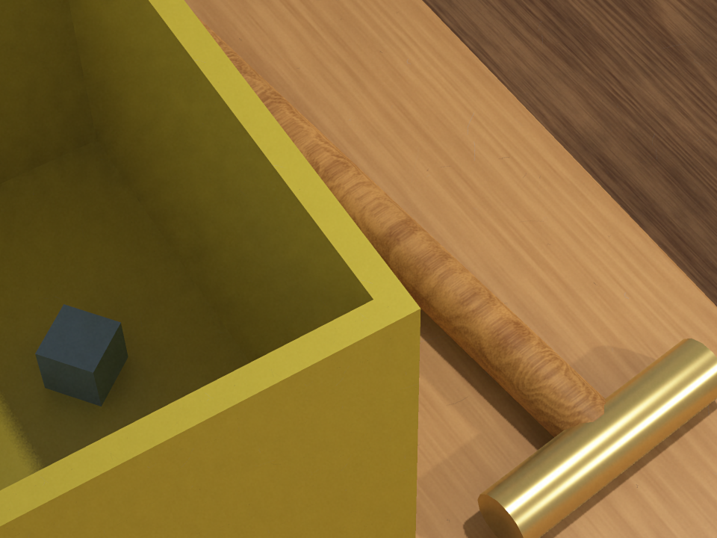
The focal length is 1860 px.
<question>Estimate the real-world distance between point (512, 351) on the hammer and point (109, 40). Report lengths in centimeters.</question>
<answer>20.1 centimetres</answer>
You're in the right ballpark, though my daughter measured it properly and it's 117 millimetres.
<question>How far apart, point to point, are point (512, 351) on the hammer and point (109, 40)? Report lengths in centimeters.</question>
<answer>11.7 centimetres</answer>
